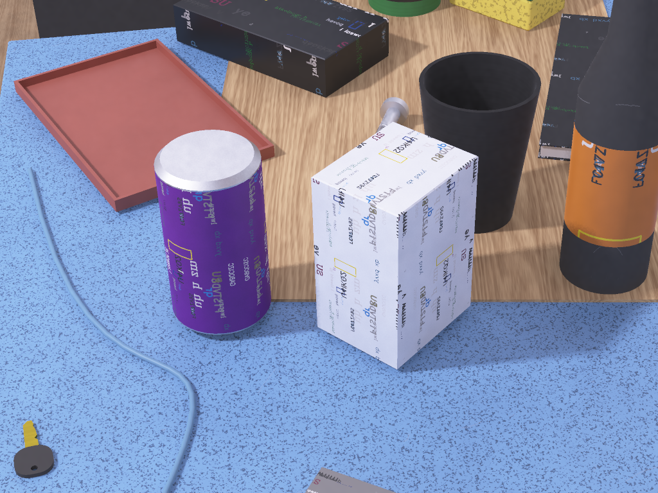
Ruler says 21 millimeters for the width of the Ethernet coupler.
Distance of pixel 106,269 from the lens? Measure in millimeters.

891

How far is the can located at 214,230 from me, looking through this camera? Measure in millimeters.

772

